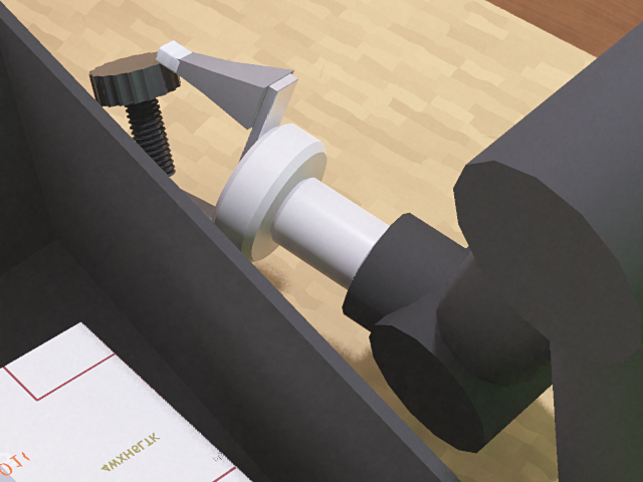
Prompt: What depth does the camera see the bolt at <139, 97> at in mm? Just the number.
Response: 836

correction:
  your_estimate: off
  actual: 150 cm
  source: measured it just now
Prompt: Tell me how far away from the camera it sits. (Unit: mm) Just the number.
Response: 1500

